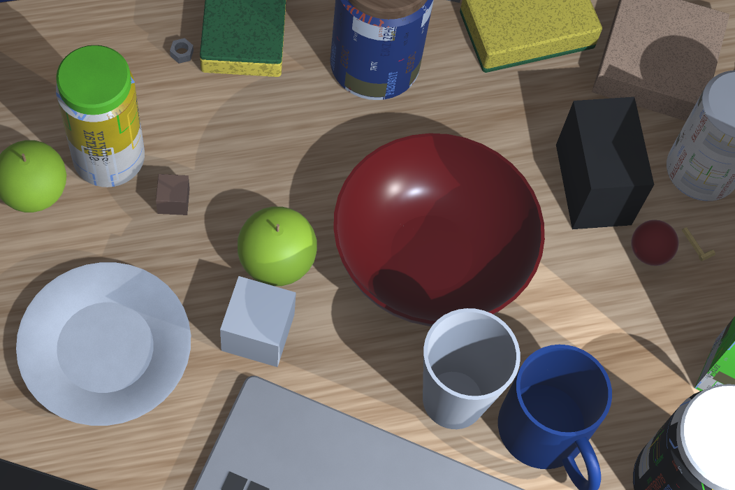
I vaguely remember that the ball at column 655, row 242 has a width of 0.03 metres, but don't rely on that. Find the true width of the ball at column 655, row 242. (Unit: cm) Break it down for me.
Distance ≈ 121.1 cm
Endpoints: (631, 242), (678, 242)
Size in pixels = 678 − 631 = 47 px
Focal length ≈ 1420 px
Actual size = distance × size in pixels / focal length = 121.1 × 47 / 1420 = 4.0 cm
